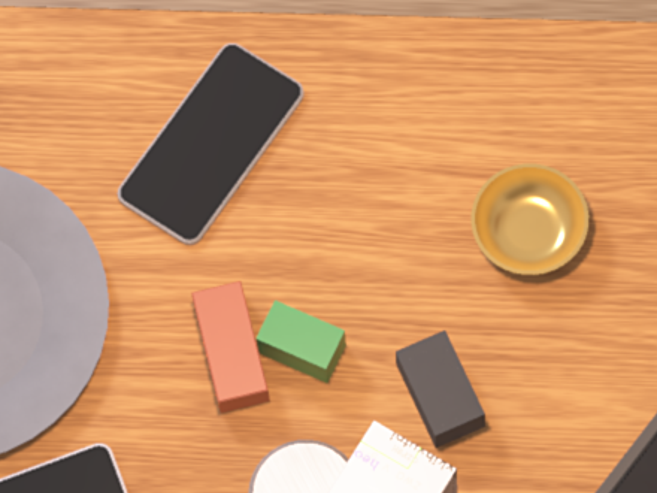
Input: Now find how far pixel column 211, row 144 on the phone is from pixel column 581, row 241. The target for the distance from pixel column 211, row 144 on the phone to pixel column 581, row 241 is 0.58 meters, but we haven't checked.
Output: 0.3 meters
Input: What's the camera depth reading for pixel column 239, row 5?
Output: 3.94 meters
